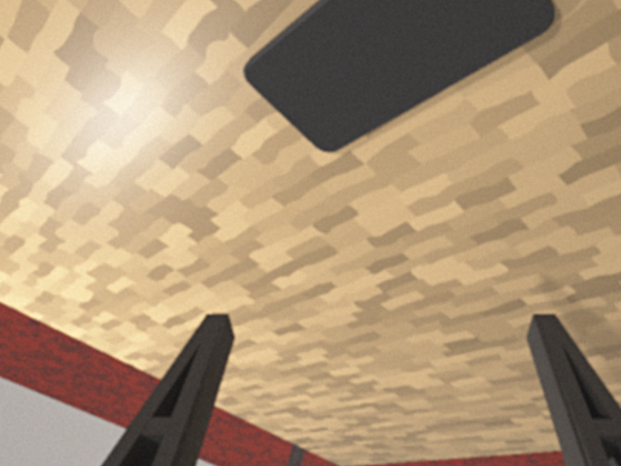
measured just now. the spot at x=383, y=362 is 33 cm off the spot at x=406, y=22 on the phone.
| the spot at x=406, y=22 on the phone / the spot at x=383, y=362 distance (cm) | 33 |
